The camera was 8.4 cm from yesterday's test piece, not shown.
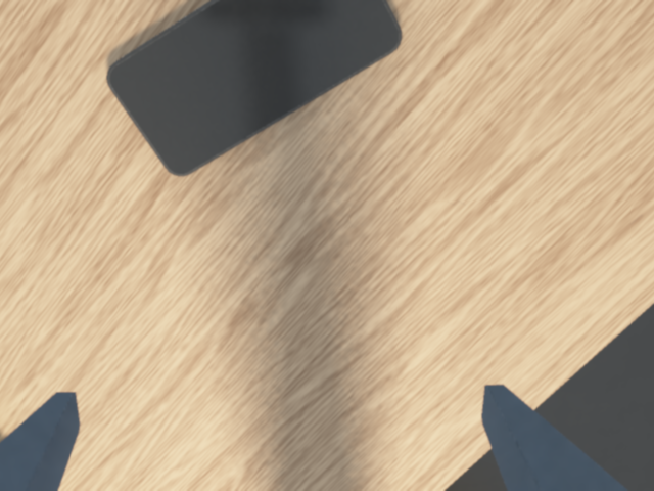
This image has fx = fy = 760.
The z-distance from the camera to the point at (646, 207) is 45.2 cm.
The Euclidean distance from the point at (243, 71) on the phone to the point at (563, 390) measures 134.8 cm.
